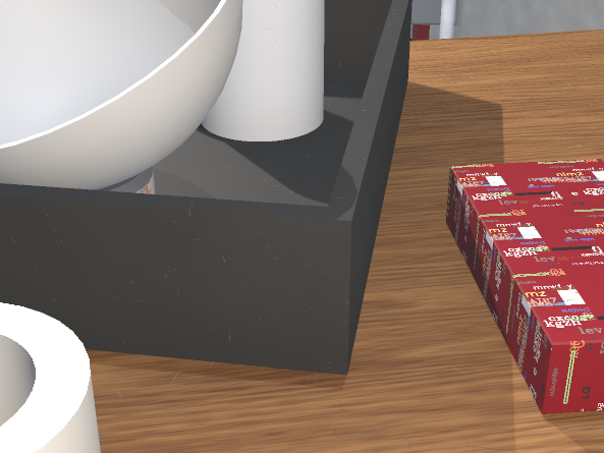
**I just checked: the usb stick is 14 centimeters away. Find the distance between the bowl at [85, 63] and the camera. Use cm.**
56.1 centimeters

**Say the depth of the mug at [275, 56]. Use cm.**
62 centimeters

